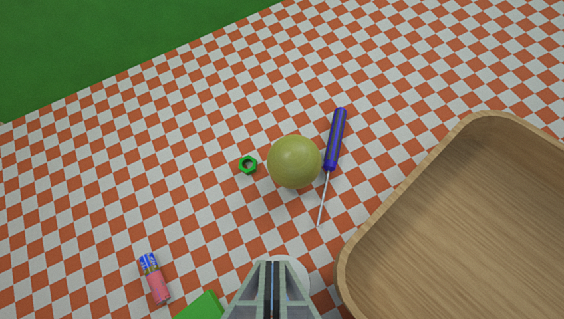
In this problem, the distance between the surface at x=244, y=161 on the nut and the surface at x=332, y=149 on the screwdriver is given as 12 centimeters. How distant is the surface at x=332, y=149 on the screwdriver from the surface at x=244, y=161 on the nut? 12 centimeters
